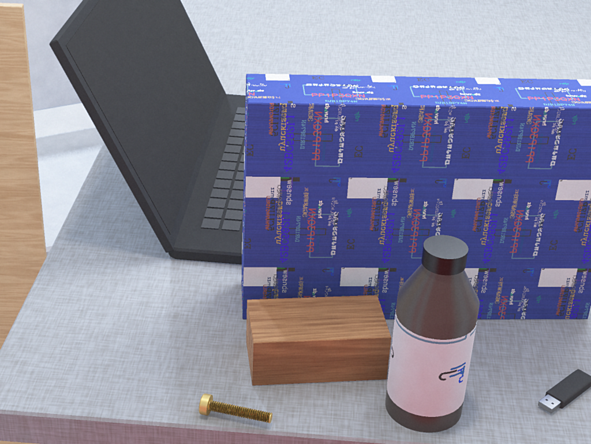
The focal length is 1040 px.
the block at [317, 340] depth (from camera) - 76.6 cm.
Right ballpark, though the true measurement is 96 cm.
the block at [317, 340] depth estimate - 96 cm.
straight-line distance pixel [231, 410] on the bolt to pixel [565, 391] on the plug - 31.4 cm.
